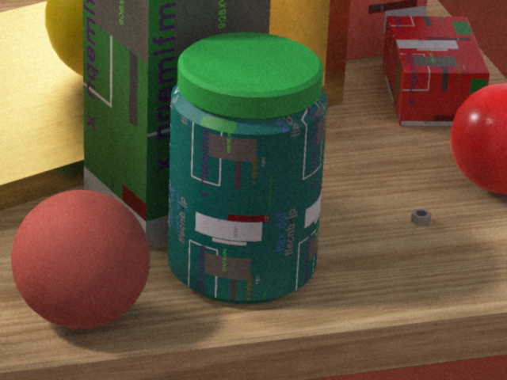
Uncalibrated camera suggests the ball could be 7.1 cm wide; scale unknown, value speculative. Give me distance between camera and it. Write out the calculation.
True span ≈ 6.5 cm
Endpoints: (11, 259), (150, 259)
Span in pixels = 150 − 11 = 139 px
Focal length ≈ 1800 px
Distance from the camera = focal length × true span / span in pixels = 1800 × 6.5 / 139 = 84.2 cm
